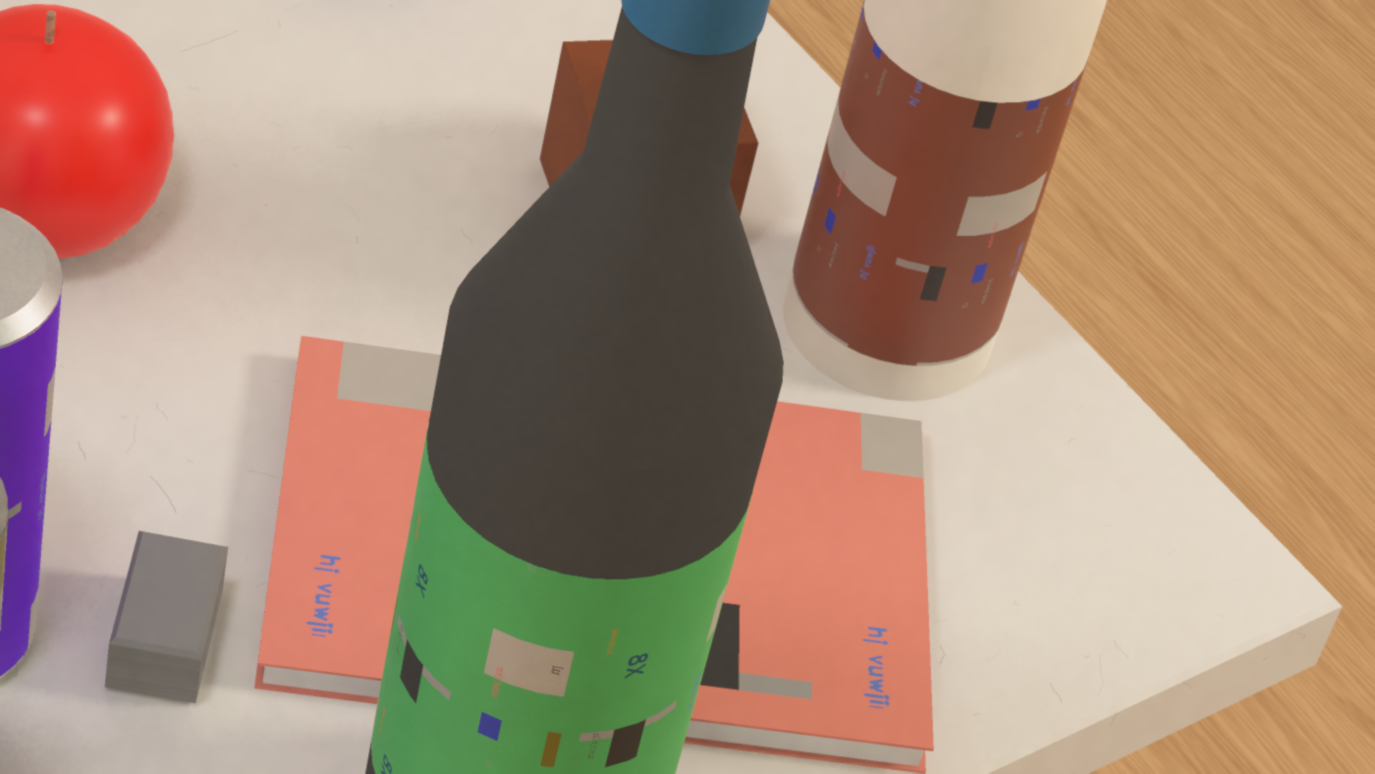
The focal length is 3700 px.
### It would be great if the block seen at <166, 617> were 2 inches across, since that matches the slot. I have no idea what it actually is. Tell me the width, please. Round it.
Maybe 1 inch.

